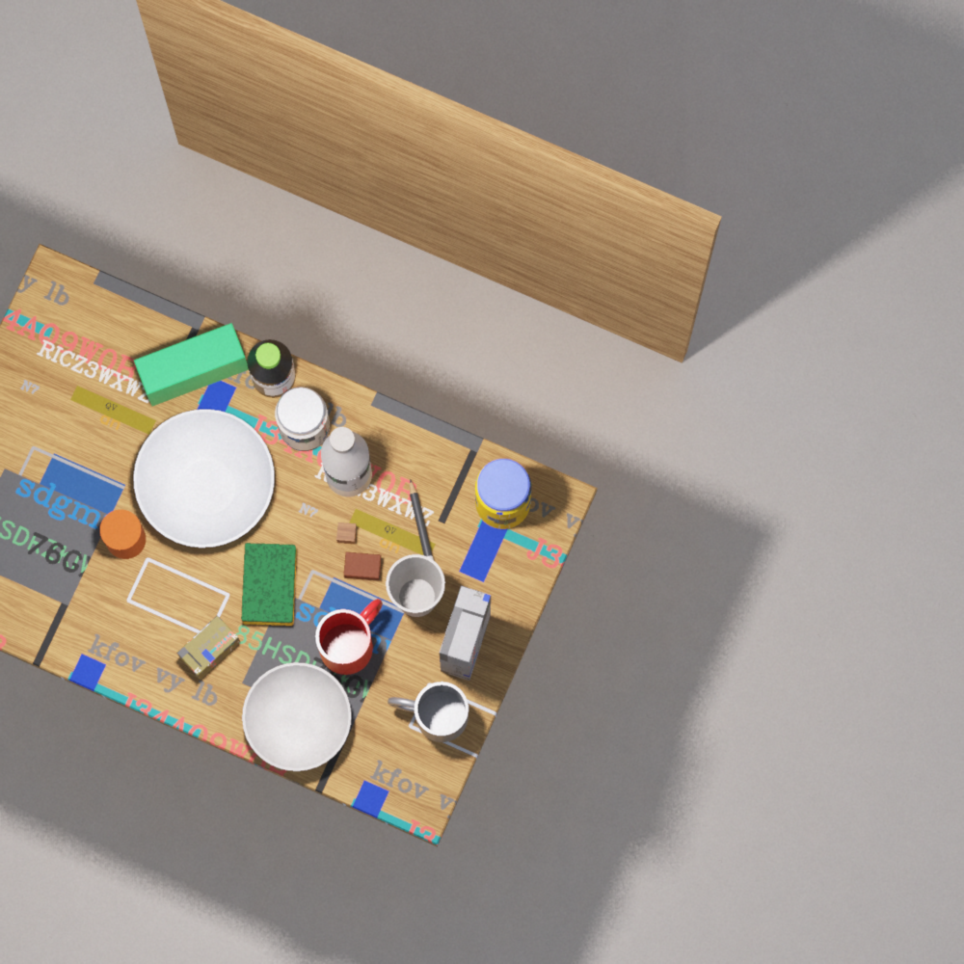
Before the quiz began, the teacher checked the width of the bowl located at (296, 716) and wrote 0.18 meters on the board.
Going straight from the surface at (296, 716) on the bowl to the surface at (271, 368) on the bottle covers 0.59 meters.
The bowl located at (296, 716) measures 0.18 meters across.
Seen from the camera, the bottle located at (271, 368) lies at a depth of 6.1 meters.
